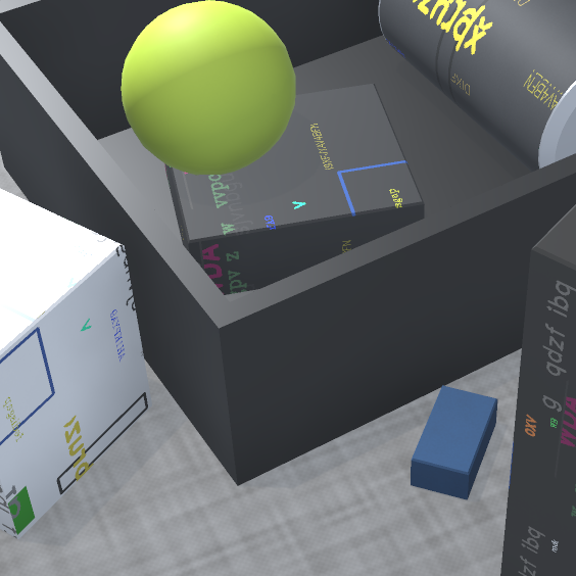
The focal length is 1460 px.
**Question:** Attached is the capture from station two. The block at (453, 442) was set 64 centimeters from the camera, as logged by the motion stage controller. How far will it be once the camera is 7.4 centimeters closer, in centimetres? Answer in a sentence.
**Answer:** Going by the figure you gave, it's 56.6 centimeters.

